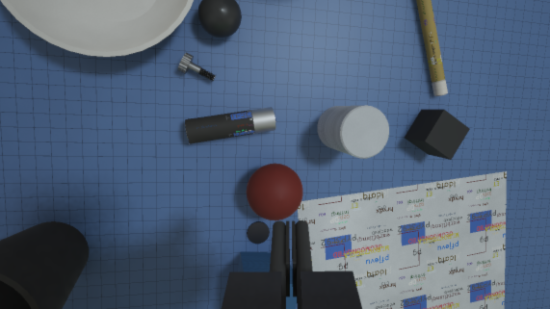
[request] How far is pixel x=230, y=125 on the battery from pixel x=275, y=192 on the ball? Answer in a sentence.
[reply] The direct distance between pixel x=230, y=125 on the battery and pixel x=275, y=192 on the ball works out to 5.8 centimeters.
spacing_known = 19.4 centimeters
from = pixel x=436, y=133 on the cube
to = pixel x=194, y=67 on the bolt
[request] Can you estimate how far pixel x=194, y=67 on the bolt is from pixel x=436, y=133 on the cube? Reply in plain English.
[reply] Straight-line distance, pixel x=436, y=133 on the cube to pixel x=194, y=67 on the bolt: 19.4 centimeters.
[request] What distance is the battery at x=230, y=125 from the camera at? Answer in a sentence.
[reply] The camera is separated from the battery at x=230, y=125 by 23.6 centimeters.
